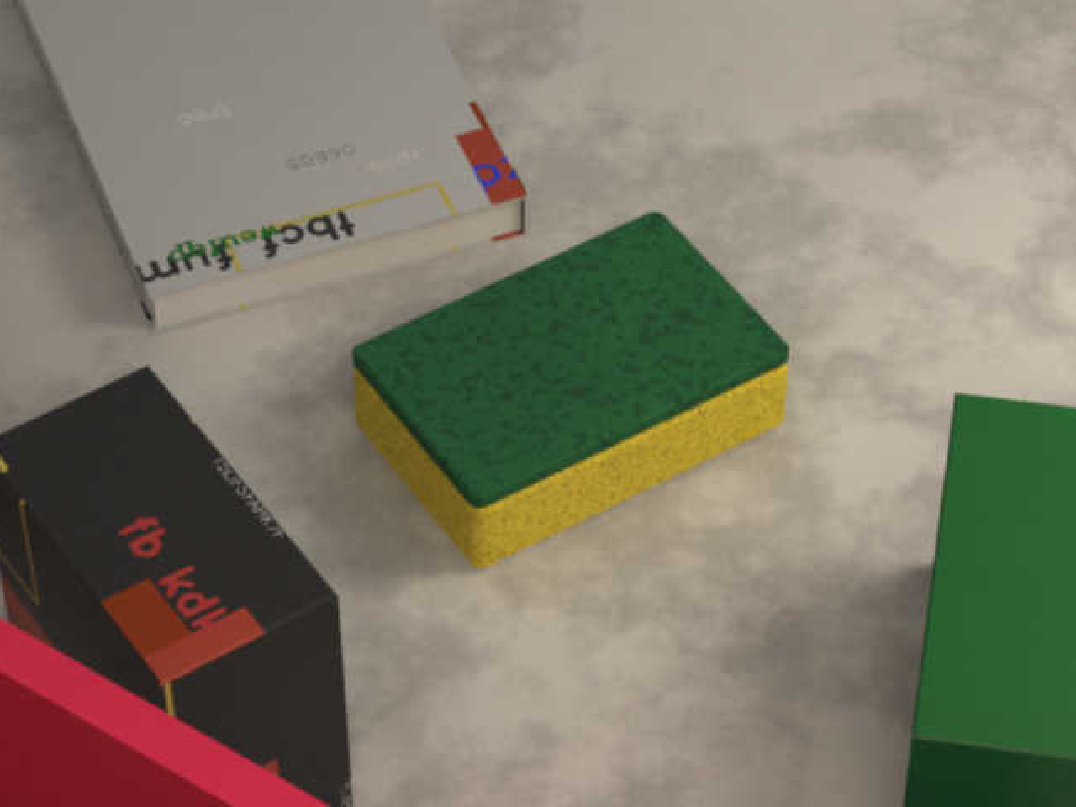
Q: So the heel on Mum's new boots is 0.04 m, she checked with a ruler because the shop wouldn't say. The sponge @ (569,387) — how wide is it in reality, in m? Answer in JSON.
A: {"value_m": 0.07}
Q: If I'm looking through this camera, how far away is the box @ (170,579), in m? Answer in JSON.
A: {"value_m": 0.84}
